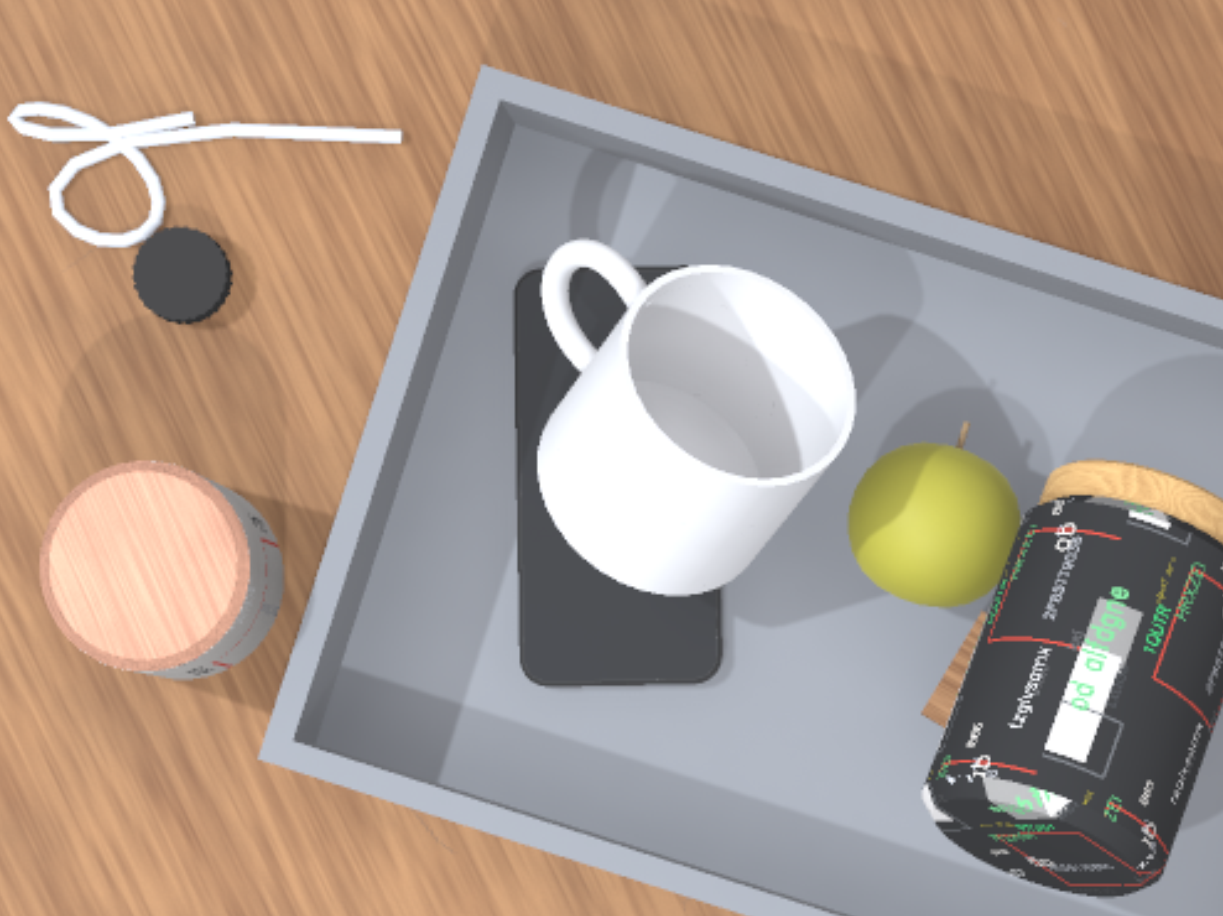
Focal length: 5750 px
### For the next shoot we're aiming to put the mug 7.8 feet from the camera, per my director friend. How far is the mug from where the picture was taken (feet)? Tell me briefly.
Around 6.9 feet.

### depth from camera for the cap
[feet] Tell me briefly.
About 6.9 feet.

